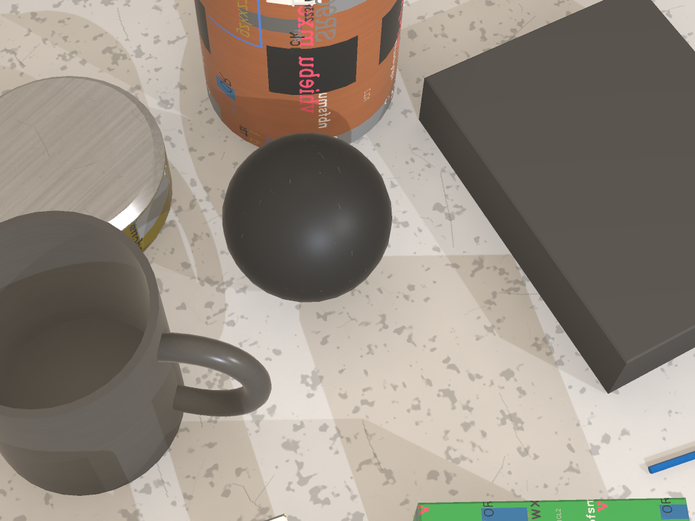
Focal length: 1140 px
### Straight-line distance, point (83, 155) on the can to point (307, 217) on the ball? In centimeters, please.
10

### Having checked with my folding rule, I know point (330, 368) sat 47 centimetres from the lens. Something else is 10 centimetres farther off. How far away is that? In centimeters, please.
57

